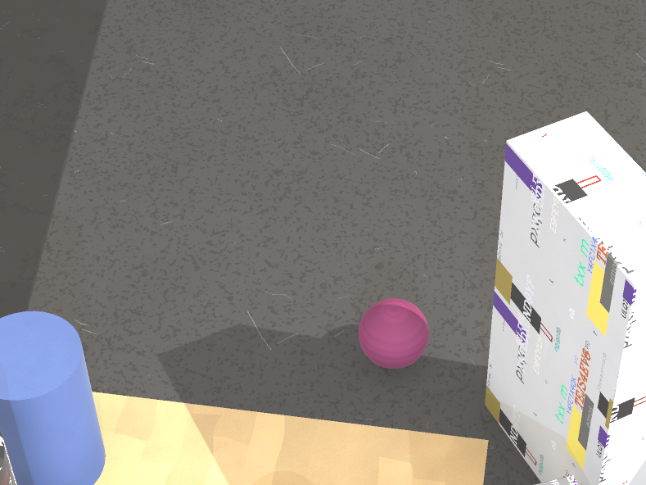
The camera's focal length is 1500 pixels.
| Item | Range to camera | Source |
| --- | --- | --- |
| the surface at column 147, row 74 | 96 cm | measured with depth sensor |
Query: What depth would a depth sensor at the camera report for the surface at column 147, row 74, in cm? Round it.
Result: 96 cm
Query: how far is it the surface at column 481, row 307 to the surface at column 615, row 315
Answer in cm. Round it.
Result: 22 cm
